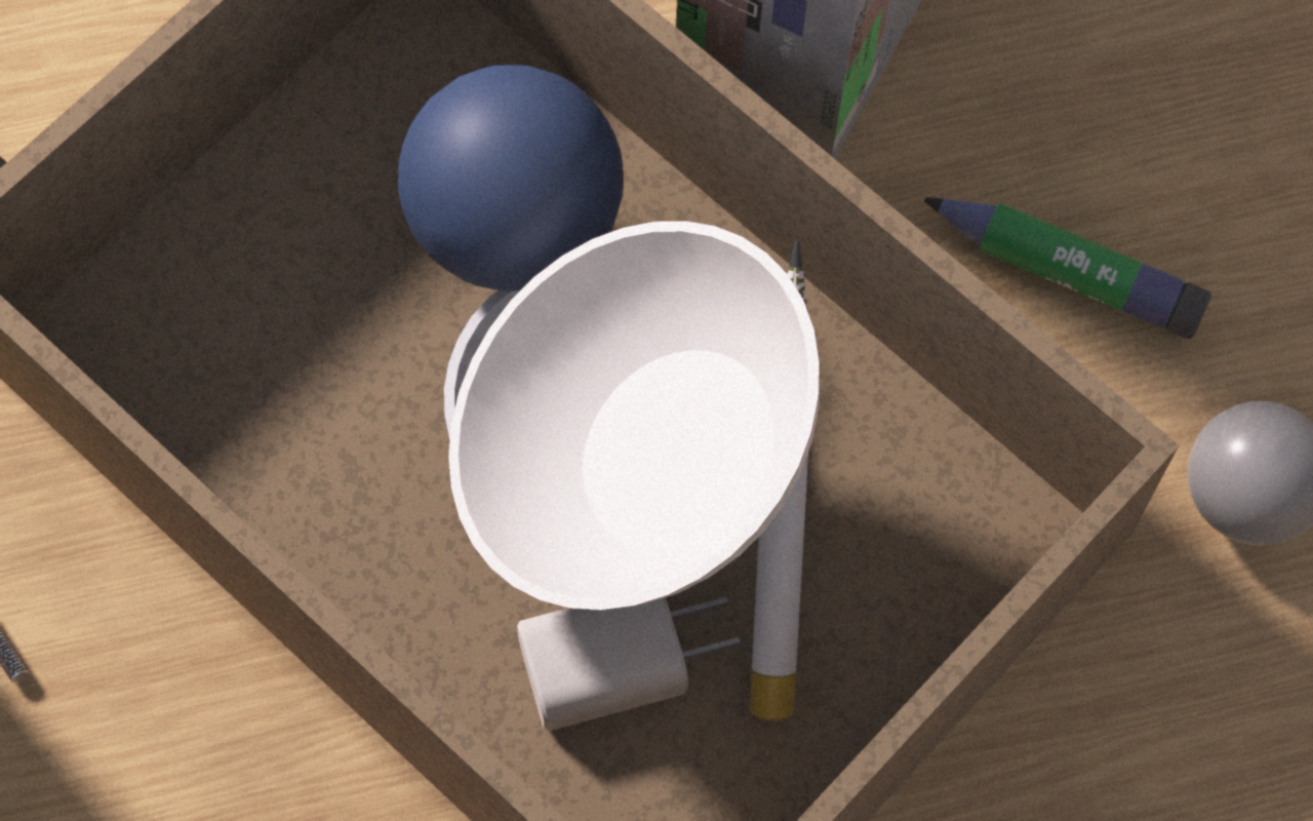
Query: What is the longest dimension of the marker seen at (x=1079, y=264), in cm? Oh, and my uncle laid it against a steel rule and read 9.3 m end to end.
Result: I think there's been a mix-up: it looks like 9.3cm, not 9.3 m.
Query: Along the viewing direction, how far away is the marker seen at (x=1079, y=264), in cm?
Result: Maybe 88.9cm.
